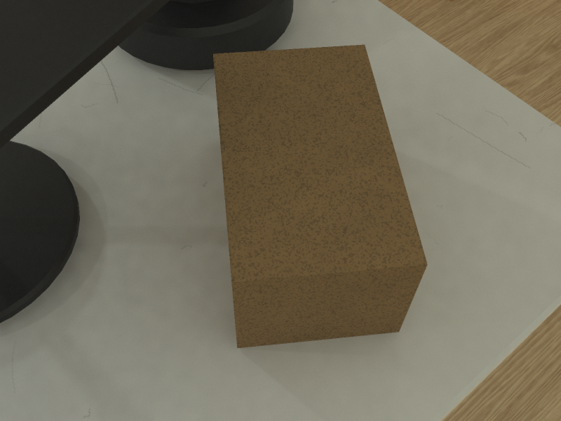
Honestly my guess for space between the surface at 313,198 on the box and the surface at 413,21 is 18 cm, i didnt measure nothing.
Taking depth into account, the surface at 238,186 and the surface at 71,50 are 9.1 cm apart.
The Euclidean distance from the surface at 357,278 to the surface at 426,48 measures 23.8 cm.
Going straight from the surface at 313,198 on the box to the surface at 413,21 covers 179 cm.
